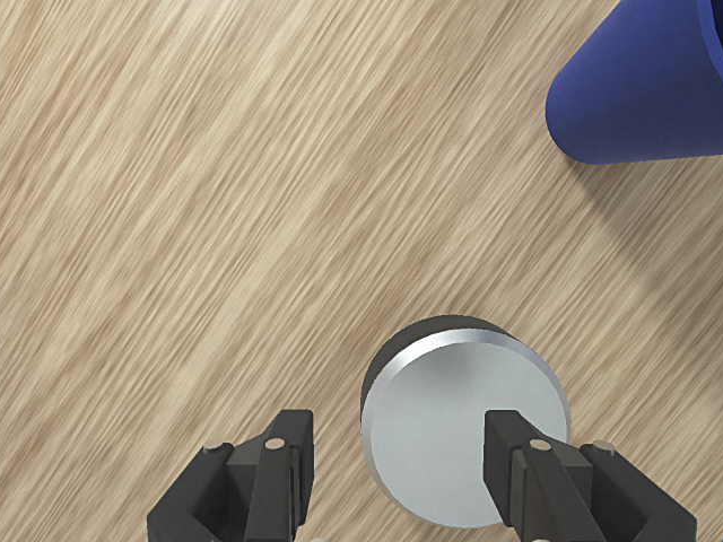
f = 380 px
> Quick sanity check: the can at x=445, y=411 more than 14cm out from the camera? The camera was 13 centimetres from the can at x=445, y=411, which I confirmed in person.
No.
